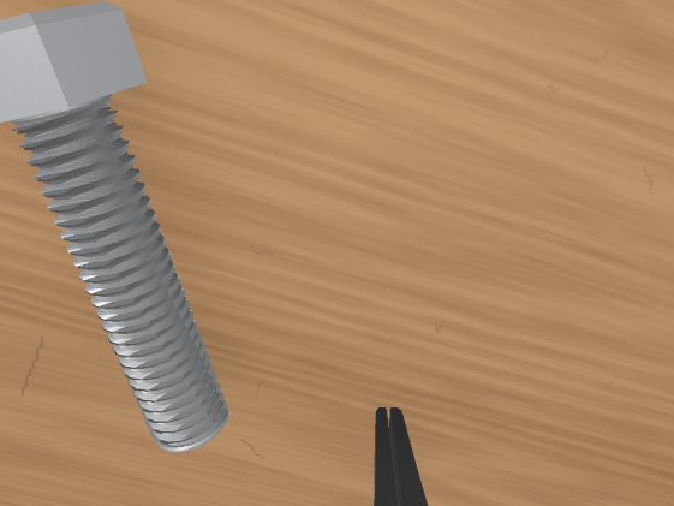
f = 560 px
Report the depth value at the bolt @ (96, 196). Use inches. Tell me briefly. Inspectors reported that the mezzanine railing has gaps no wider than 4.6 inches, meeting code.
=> It's 3.4 inches away.
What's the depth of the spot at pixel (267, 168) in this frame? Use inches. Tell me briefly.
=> Estimated at 4.1 inches.
